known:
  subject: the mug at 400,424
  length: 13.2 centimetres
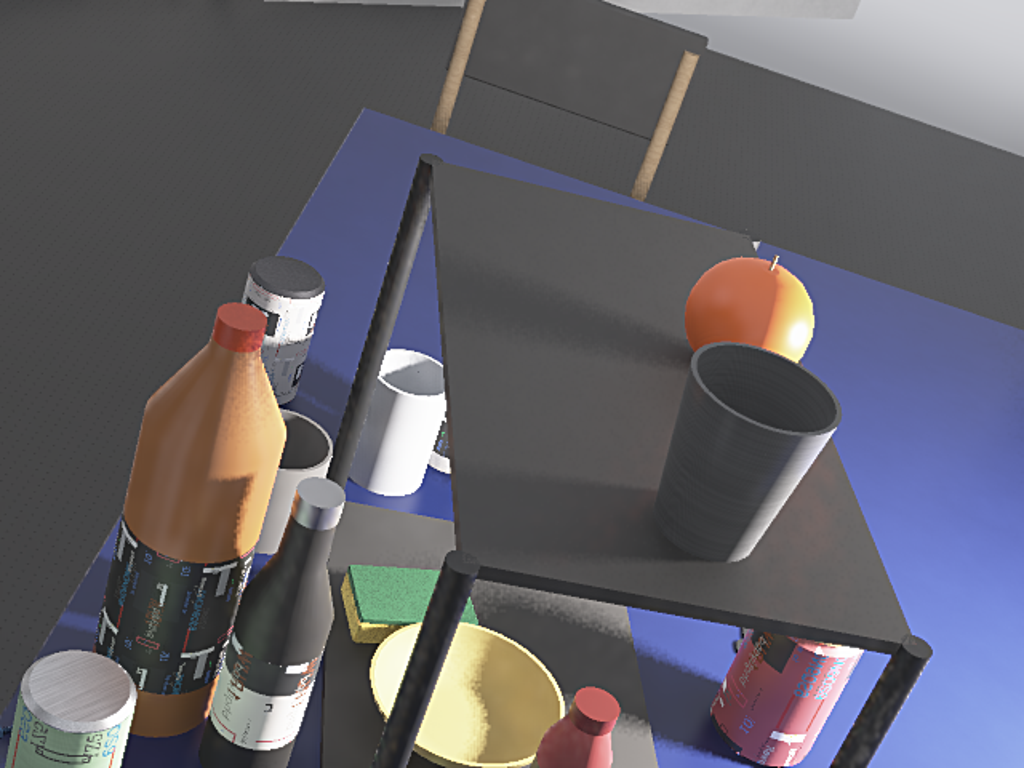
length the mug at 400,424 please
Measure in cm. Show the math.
True size = 13.2 cm (as stated)
Answer: 13.2 cm
